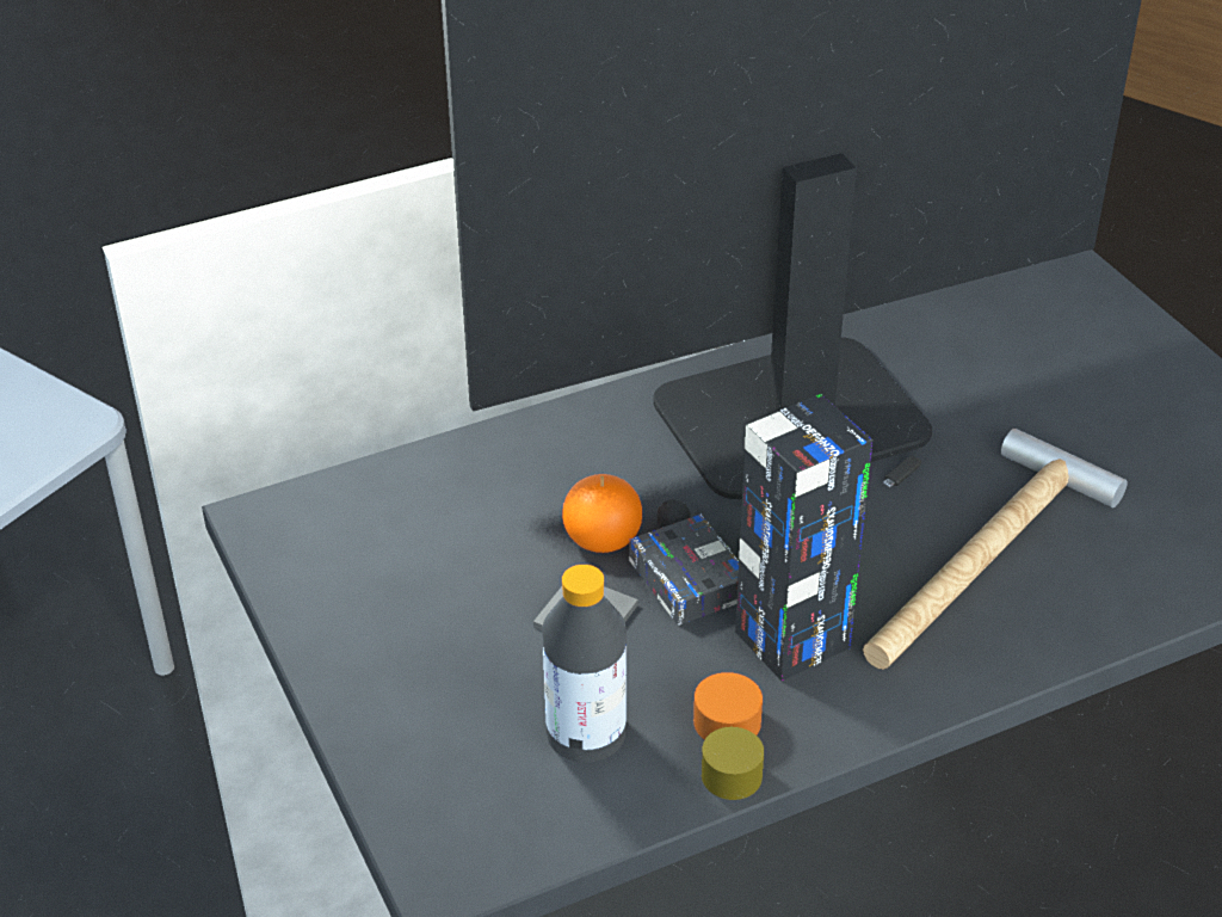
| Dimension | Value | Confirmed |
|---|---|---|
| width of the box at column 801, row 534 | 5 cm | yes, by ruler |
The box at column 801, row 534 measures 5 cm across.
